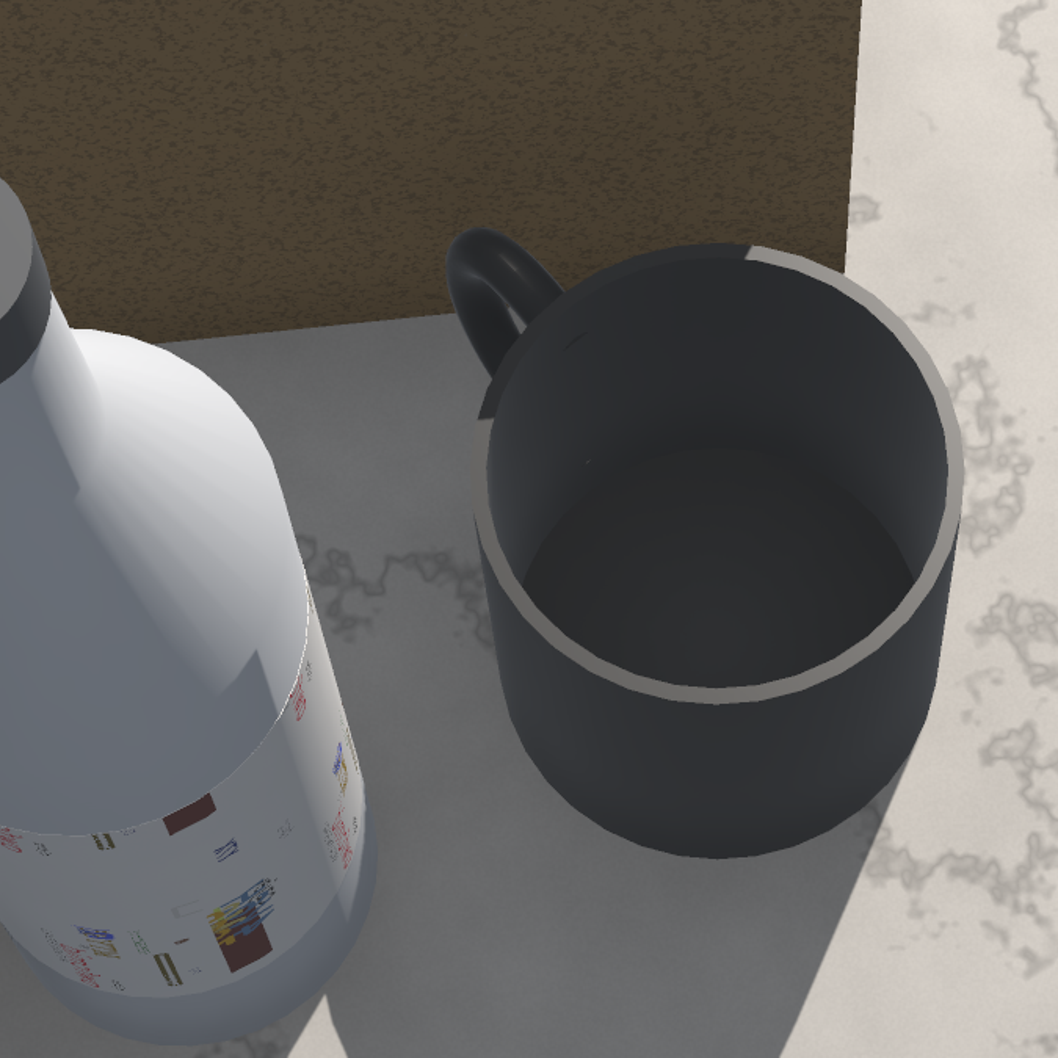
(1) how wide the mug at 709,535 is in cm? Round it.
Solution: 9 cm.
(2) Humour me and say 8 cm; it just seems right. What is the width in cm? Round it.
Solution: 9 cm.
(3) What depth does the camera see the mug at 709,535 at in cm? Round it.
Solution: 87 cm.
